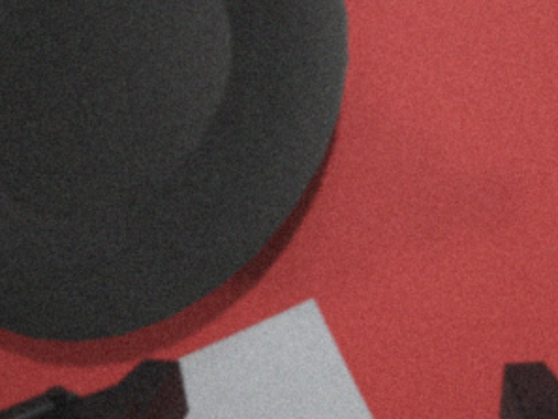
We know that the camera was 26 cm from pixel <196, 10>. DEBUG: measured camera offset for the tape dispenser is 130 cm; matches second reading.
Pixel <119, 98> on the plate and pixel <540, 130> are 20 cm apart.
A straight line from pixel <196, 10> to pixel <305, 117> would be 8.6 cm long.
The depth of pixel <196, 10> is 26 cm.
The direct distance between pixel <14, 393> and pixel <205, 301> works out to 11.4 cm.
